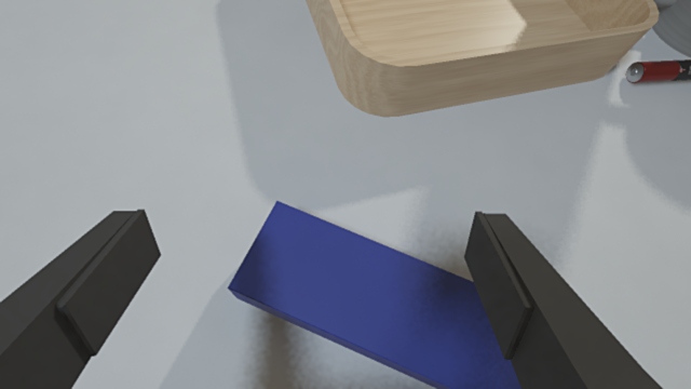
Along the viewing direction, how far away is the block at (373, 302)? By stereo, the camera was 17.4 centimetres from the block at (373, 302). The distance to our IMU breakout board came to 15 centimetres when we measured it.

17.4 centimetres.

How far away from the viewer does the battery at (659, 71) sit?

It's 29.1 centimetres away.

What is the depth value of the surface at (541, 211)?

It's 23.8 centimetres away.

